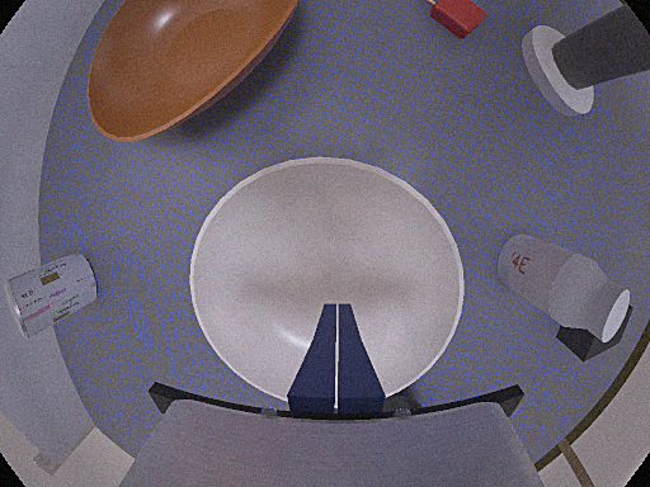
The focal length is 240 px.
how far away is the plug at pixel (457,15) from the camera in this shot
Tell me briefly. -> Maybe 98 mm.
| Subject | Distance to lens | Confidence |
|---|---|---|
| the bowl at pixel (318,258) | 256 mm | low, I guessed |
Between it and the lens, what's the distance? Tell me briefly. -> Depth: 161 mm.
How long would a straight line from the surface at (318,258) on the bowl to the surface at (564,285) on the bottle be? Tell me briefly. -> My estimate is 156 mm.
